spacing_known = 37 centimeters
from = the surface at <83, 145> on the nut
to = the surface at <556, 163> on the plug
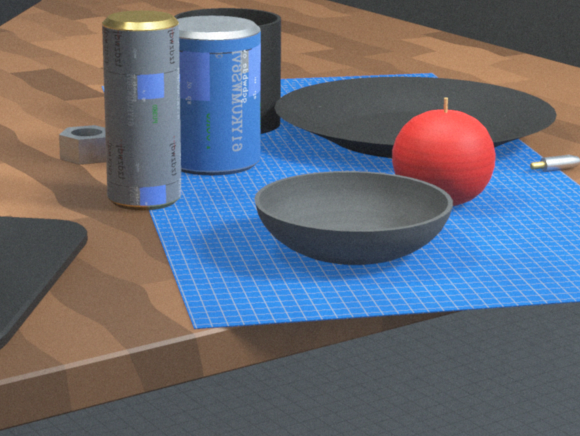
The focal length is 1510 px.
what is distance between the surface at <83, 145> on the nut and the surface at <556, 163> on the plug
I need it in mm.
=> 370
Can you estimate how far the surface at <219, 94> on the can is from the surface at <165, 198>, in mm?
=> 106
